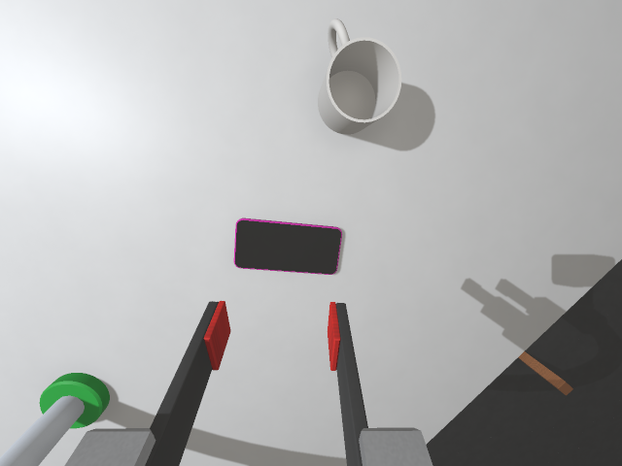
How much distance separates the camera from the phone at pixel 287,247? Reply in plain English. The depth of the phone at pixel 287,247 is 0.376 m.
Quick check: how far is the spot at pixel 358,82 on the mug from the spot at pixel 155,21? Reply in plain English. A string stretched from the spot at pixel 358,82 on the mug to the spot at pixel 155,21 would measure 0.265 m.
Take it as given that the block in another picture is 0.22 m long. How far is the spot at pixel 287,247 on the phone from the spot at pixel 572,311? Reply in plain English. The distance from the spot at pixel 287,247 on the phone to the spot at pixel 572,311 is 2.029 m.
